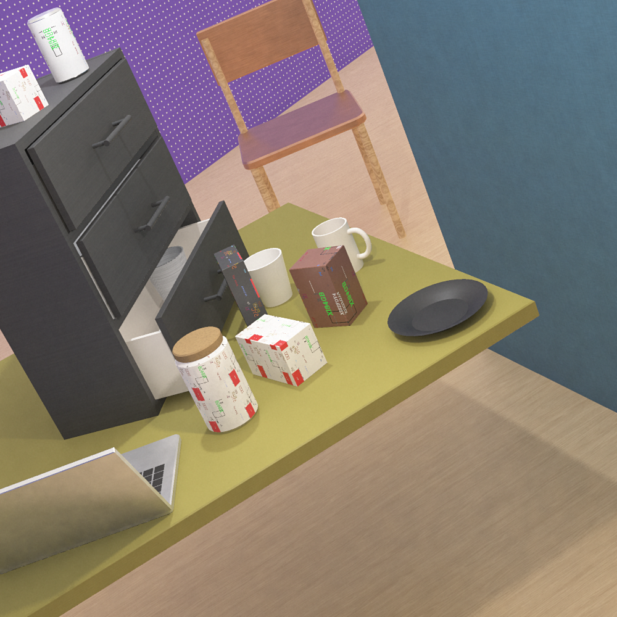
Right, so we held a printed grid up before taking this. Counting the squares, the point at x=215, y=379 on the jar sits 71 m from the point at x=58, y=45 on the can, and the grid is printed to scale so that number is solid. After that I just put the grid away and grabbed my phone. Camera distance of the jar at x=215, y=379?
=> approx. 165 centimeters
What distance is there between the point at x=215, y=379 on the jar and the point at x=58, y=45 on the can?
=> About 71 centimeters, going by the photo. Is 71 m a typo?
